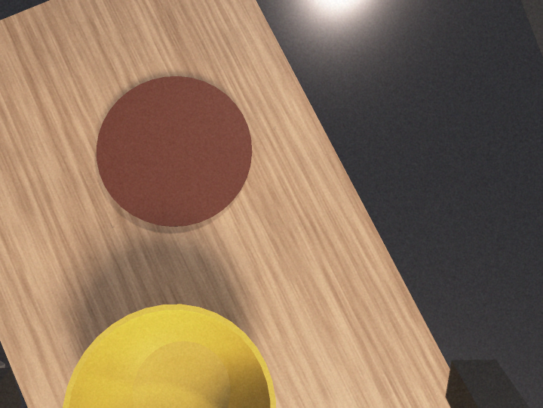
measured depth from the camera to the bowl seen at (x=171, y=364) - 10.3 inches
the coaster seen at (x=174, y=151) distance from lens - 11 inches
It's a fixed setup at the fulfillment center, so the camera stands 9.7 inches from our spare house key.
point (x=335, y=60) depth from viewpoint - 11.8 inches
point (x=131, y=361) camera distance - 10 inches
